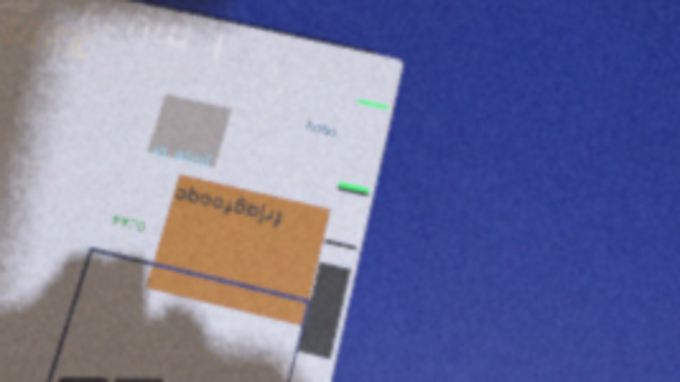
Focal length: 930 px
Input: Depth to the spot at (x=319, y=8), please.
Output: Its depth is about 265 mm.
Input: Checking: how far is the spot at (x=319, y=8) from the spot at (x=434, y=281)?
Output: My estimate is 84 mm.
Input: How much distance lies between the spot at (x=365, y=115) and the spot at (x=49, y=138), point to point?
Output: That's roughly 77 mm.
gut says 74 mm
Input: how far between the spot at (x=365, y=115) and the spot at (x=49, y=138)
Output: Just about 77 mm.
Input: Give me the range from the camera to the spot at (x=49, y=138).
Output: It's roughly 222 mm from the lens.
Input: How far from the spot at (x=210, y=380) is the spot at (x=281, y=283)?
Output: 27 mm or so.
